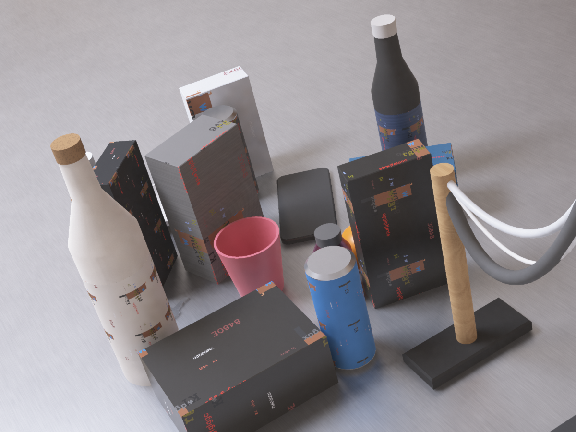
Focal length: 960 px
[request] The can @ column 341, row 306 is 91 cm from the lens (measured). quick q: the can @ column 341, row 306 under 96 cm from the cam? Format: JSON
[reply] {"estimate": true}
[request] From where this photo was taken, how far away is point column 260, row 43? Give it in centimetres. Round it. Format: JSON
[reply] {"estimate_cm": 163}
